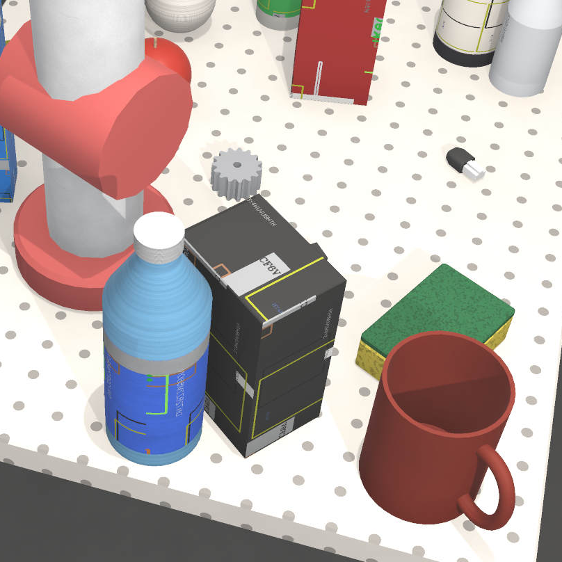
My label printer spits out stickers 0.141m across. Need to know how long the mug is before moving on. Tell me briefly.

Estimated 0.13m.

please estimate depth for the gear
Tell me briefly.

Approximately 1.011m.

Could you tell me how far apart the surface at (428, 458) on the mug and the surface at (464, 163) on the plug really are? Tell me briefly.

Approximately 0.354m.

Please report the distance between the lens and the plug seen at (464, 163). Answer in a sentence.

Its depth is about 1.04m.

